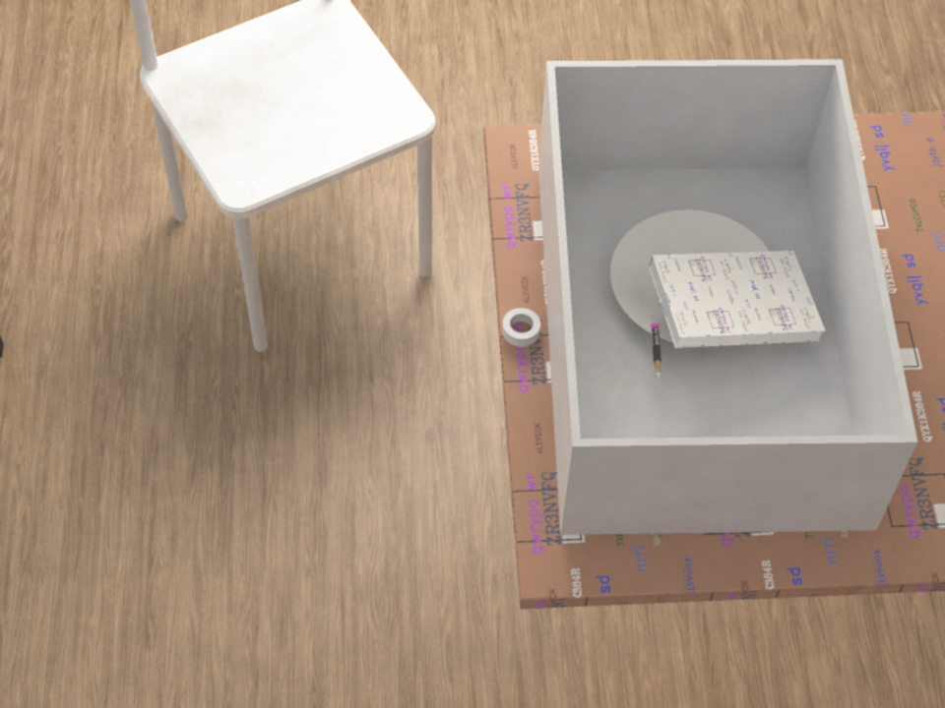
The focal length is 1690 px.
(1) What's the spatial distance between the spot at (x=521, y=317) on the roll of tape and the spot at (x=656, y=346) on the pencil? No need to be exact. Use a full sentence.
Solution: Going straight from the spot at (x=521, y=317) on the roll of tape to the spot at (x=656, y=346) on the pencil covers 0.2 meters.
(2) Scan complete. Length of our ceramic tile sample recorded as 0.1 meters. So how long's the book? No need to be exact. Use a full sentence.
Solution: The overall length of the book works out to 0.2 meters.
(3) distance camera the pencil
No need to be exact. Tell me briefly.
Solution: Measured from the camera, the pencil is 2.2 meters away.
